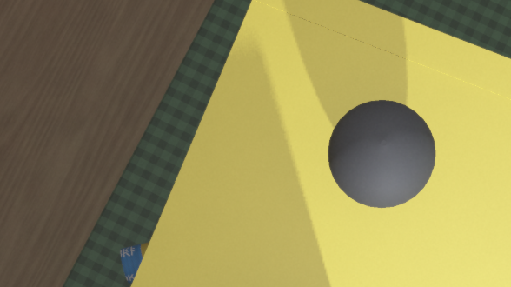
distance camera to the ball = 50cm
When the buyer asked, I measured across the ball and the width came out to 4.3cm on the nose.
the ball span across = 4.3cm
